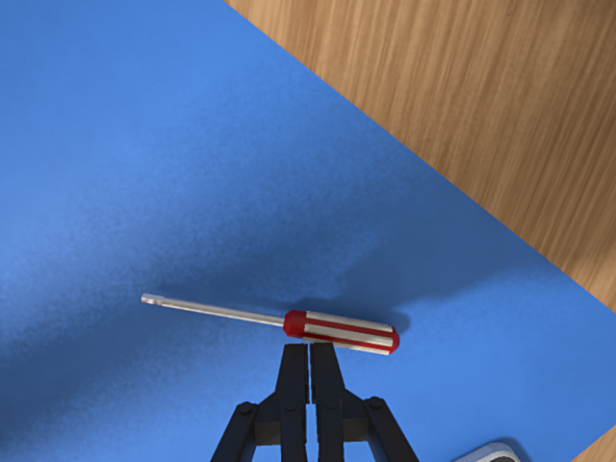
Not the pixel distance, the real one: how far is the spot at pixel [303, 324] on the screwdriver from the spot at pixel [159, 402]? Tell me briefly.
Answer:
They're about 9.9 cm apart.
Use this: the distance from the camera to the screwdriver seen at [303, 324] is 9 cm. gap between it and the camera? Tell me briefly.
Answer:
9 cm, as you mentioned.
